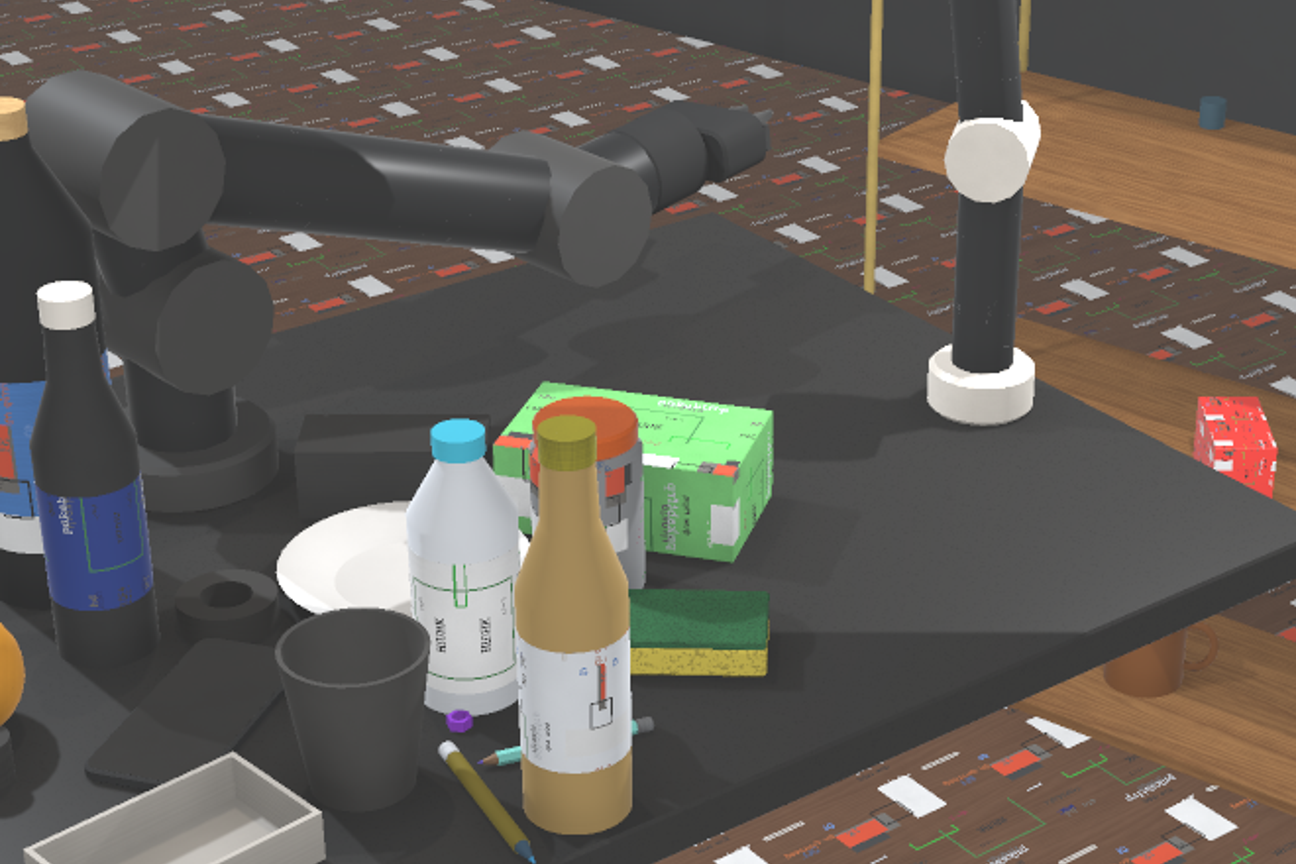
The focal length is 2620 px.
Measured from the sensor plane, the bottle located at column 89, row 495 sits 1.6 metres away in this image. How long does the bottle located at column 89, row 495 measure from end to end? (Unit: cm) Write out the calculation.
Depth = 160.0 cm (from the question)
Opposite edges: (63, 281), (110, 667)
Size in pixels = sqrt((110 - 63)**2 + (667 - 281)**2) = 389 px
Actual size = depth * size in pixels / focal length = 160.0 * 389 / 2620 = 23.8 cm
